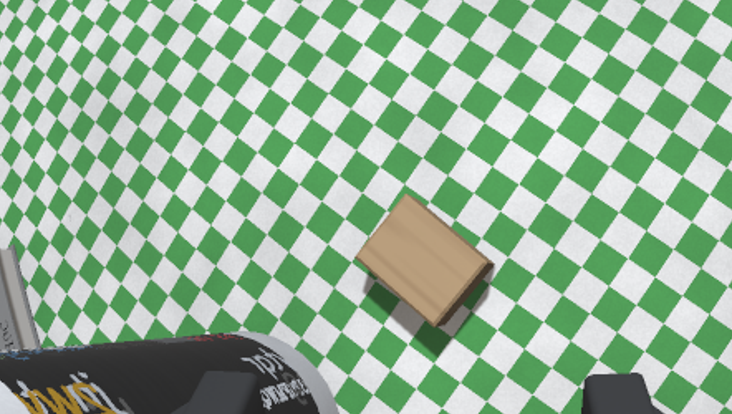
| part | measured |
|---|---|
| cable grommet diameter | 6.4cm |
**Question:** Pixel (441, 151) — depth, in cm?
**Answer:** Maybe 21.9cm.

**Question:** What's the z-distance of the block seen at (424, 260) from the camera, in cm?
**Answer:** Somewhere near 19.9cm.

